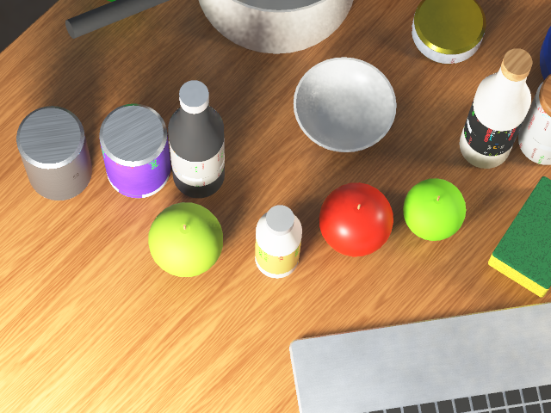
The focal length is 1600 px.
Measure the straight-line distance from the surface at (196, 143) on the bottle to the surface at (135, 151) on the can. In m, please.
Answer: 0.08
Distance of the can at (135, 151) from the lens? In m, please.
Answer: 1.74
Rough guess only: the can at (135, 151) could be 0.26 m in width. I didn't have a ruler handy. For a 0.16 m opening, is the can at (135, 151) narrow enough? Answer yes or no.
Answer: yes
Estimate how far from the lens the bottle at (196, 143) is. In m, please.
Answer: 1.7
